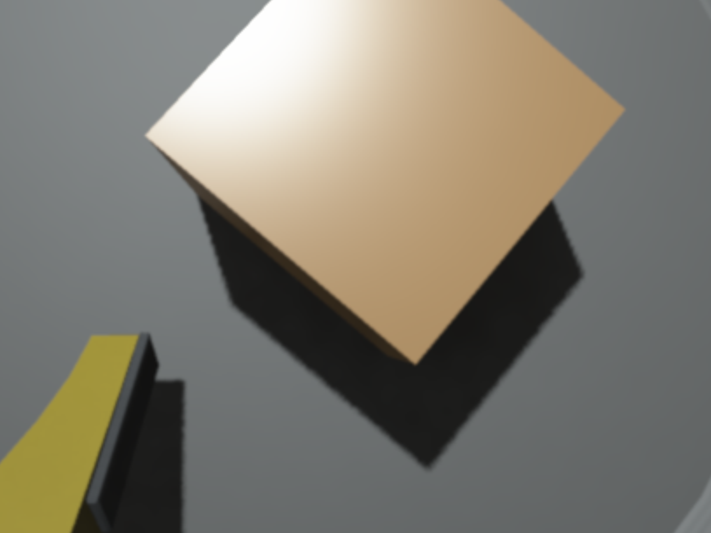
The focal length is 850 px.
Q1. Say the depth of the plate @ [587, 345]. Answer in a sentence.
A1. The plate @ [587, 345] is at a depth of 12.3 cm.

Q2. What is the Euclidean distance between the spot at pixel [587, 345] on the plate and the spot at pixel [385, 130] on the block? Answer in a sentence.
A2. The segment joining the spot at pixel [587, 345] on the plate and the spot at pixel [385, 130] on the block has a length of 5.3 cm.

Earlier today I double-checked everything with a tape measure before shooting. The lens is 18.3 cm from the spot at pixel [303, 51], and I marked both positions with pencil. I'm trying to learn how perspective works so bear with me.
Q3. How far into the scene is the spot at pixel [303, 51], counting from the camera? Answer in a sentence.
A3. Relative to the camera, the spot at pixel [303, 51] sits at a depth of 18.3 cm.

